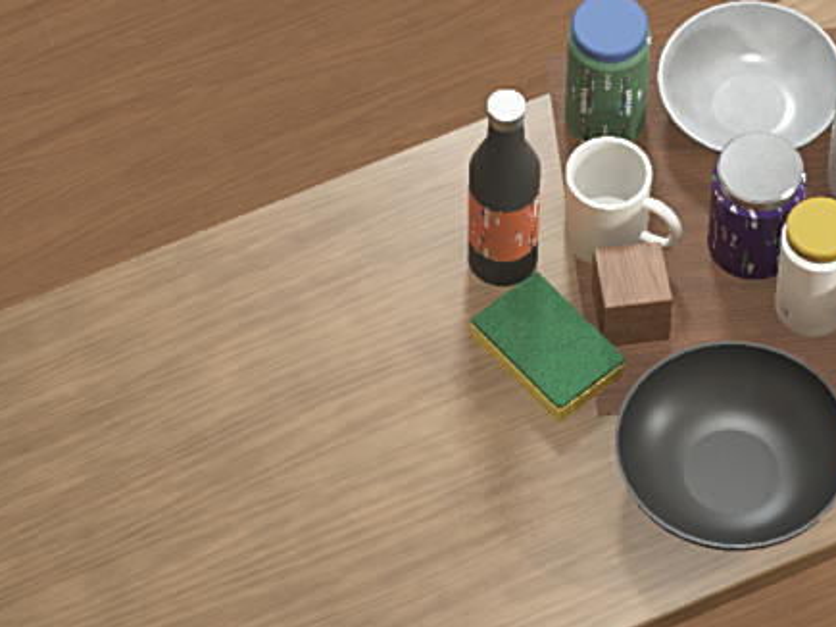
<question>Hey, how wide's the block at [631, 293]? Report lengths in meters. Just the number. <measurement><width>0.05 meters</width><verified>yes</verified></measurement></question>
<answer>0.05</answer>
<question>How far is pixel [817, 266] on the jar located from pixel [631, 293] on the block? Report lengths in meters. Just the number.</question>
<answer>0.13</answer>
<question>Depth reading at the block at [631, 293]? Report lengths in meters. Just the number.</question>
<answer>3.86</answer>
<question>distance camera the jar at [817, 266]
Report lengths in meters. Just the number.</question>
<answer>3.82</answer>
